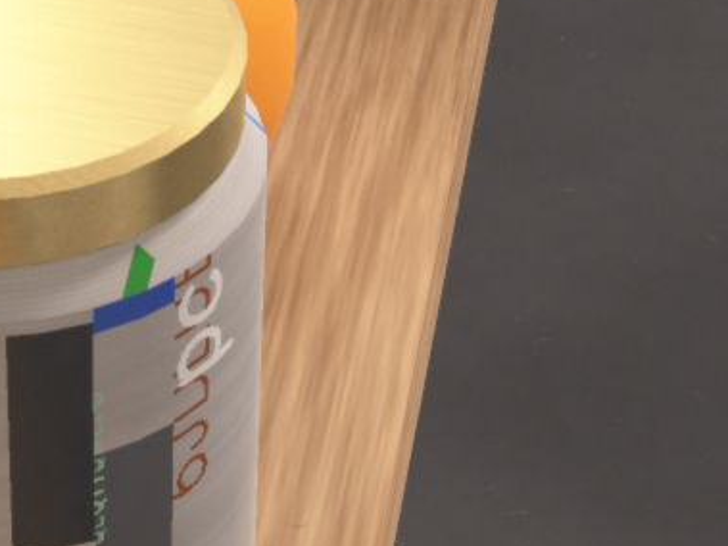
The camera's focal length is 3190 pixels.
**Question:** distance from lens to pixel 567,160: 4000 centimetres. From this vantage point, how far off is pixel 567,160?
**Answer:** It looks closer to 206.3 centimetres, so I'd double-check that 4000 centimetres.

